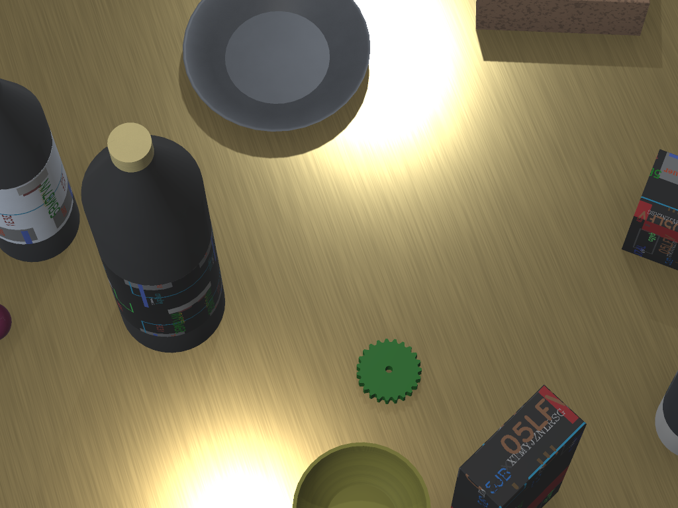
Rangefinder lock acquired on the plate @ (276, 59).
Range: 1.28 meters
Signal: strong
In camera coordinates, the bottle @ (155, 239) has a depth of 1.02 meters.
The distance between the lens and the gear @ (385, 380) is 1.18 meters.
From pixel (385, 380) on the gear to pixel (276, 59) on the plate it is 0.26 meters.
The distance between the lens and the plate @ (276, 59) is 1.28 meters.
